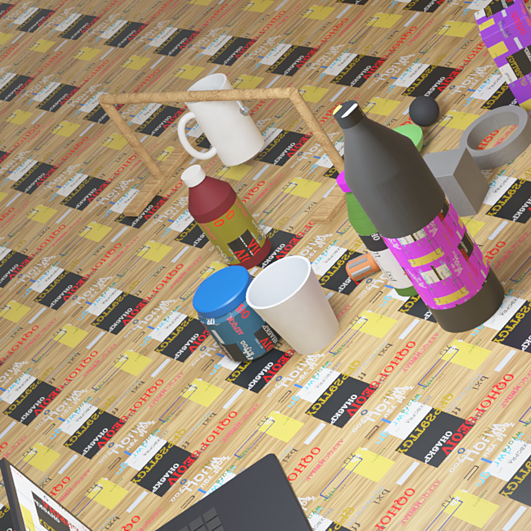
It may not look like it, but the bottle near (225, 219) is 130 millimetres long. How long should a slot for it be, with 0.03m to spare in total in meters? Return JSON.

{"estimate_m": 0.16}

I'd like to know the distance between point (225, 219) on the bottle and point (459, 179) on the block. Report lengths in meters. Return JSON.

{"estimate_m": 0.28}

